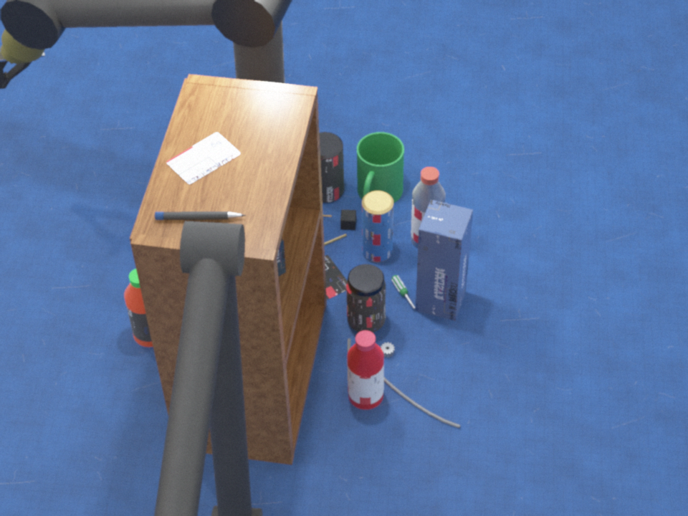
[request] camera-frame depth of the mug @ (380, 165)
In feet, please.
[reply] Approximately 7.6 ft.
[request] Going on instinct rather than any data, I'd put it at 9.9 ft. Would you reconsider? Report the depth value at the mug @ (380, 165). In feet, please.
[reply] Approximately 7.6 ft.
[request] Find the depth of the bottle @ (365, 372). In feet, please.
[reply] Approximately 6.7 ft.
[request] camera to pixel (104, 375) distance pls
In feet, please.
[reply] Approximately 7.1 ft.
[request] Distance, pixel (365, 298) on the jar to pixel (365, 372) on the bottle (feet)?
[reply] Approximately 0.5 ft.
